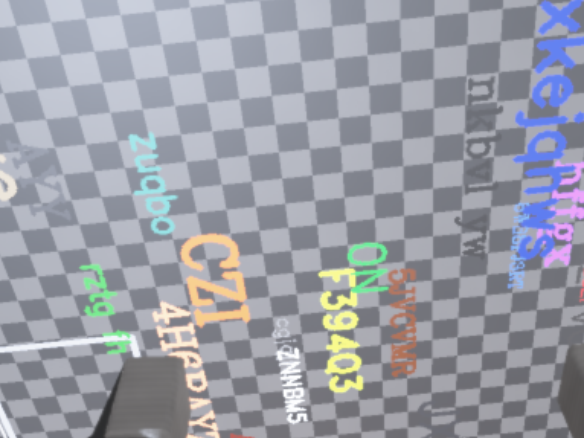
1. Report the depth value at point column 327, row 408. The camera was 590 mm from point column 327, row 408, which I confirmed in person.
590 mm
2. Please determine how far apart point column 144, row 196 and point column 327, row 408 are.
around 240 mm
